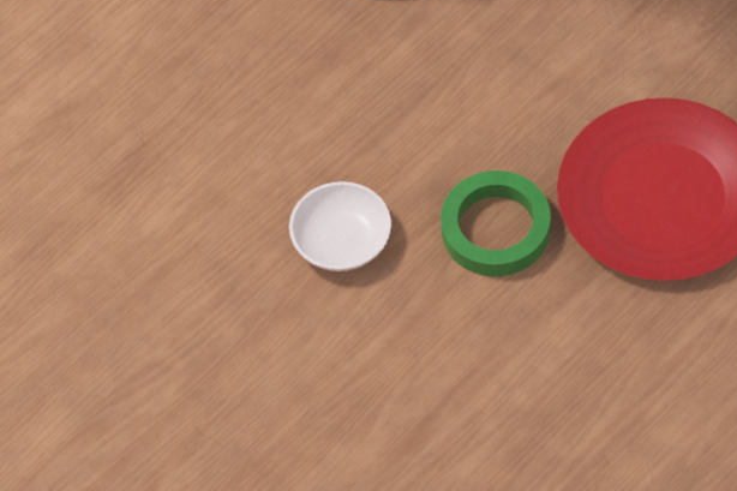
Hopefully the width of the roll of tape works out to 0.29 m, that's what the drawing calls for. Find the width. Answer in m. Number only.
0.11

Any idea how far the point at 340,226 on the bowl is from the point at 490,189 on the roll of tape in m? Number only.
0.15

